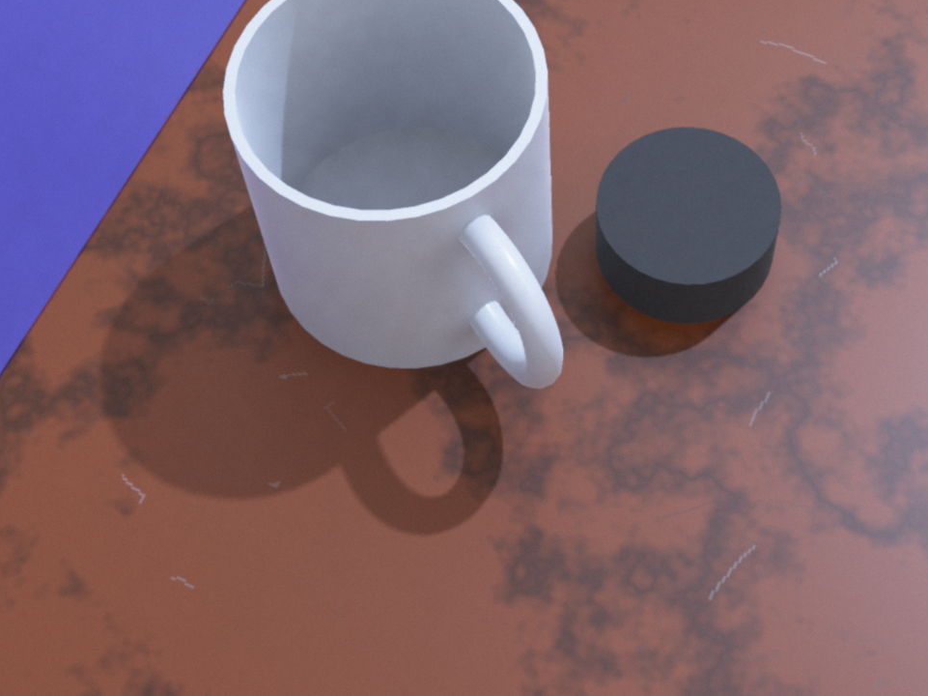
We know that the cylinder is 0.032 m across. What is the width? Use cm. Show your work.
Actual span = 3.2 cm (as stated)
No estimate is needed, so the answer is 3.2 cm.
